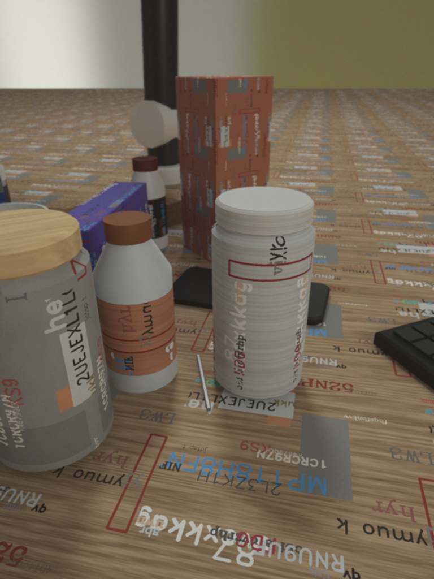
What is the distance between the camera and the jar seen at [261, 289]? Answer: About 0.257 metres.
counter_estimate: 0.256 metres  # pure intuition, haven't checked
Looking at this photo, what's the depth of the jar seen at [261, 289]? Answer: About 0.257 metres.
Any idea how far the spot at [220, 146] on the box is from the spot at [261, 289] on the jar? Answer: About 0.239 metres.
